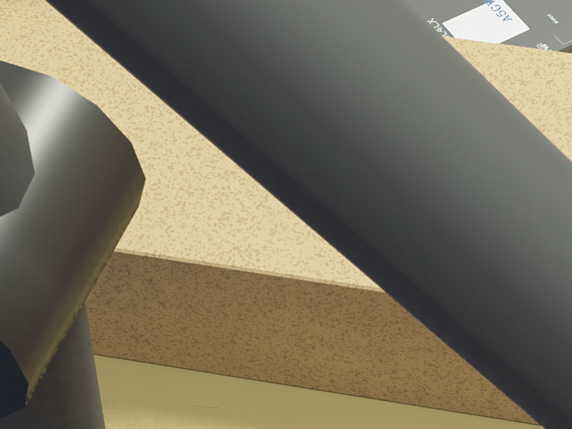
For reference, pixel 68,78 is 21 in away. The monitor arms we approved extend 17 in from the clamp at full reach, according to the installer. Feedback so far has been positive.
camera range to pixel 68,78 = 21 in
